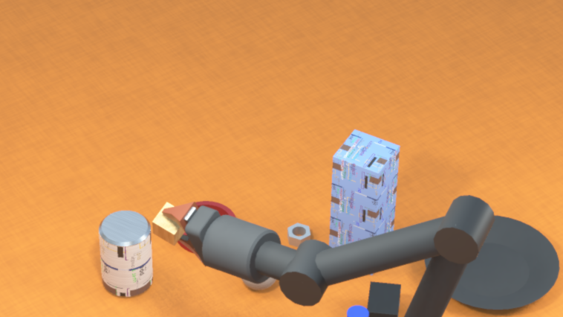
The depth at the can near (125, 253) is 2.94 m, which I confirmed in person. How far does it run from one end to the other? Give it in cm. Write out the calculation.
Depth ≈ 294.0 cm (given)
Opposite edges: (124, 210), (127, 296)
Span in pixels = √((127 − 124)² + (296 − 210)²) = 86 px
Focal length ≈ 2040 px
Physical span = depth × span in pixels / focal length = 294.0 × 86 / 2040 = 12.4 cm
